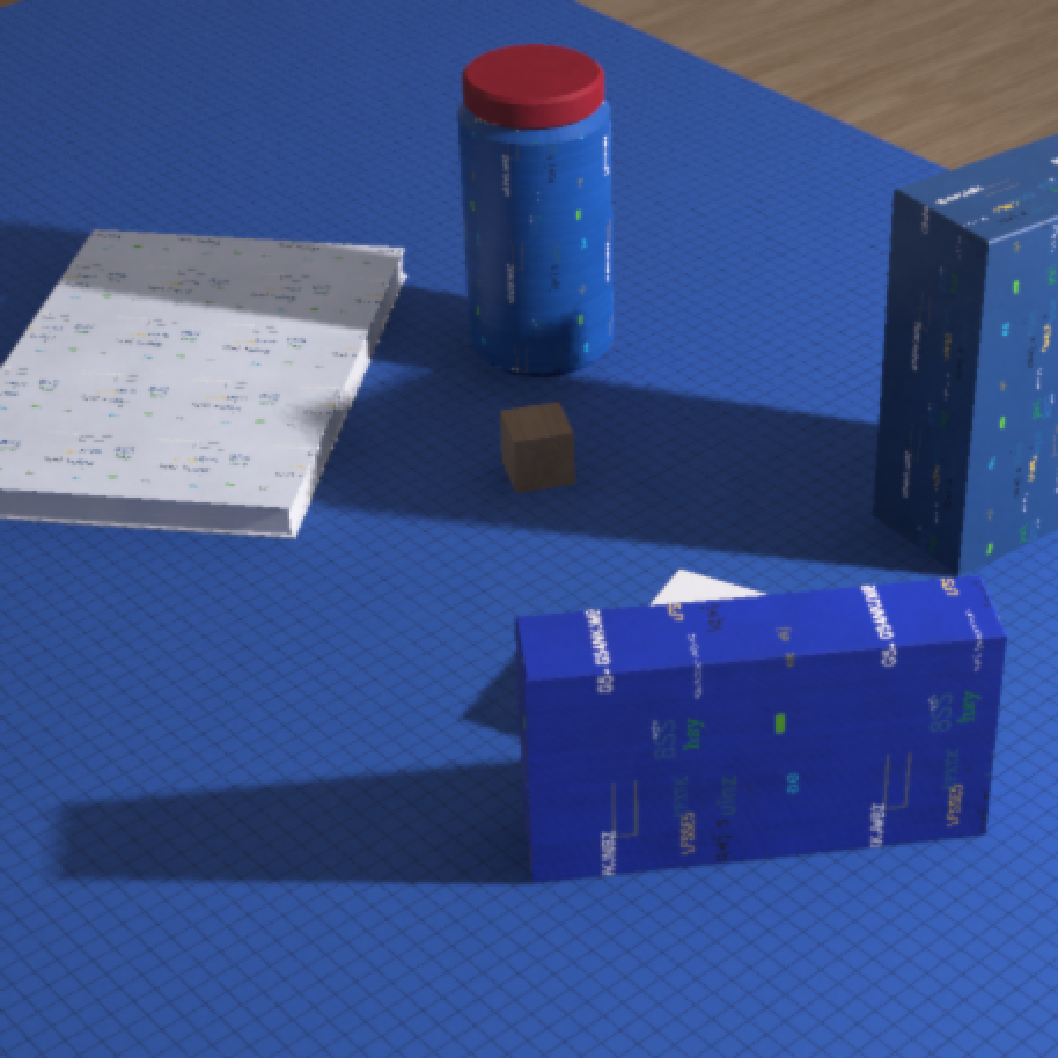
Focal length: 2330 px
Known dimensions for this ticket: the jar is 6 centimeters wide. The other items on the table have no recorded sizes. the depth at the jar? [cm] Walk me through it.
Physical span = 6.0 cm, as given
Edge pixels: (465, 211), (611, 209)
Span in pixels = √((611 - 465)² + (211 - 209)²) = 146 px
Distance from the camera = focal length · physical span / span in pixels = 2330 · 6.0 / 146 = 95.8 cm
